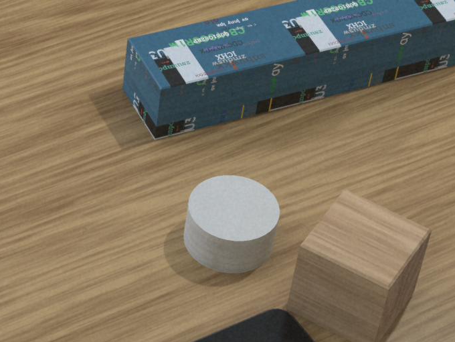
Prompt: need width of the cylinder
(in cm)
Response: 4.7 cm

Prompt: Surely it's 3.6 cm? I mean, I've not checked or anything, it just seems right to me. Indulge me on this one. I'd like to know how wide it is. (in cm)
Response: 4.7 cm

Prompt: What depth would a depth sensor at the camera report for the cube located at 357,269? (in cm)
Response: 90.1 cm

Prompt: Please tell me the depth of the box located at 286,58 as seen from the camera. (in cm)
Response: 102.2 cm

